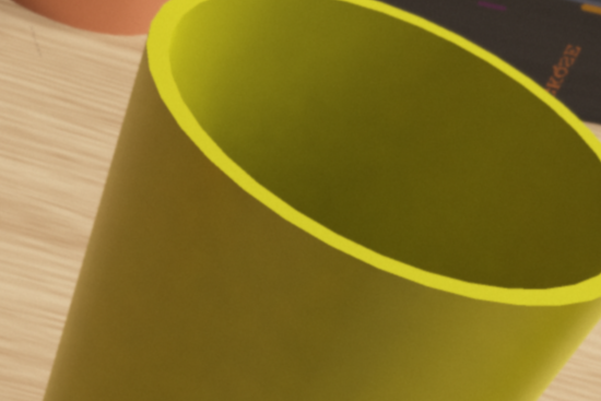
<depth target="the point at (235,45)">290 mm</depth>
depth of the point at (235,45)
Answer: Depth: 290 mm.
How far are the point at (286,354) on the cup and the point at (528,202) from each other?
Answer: I get 62 mm.
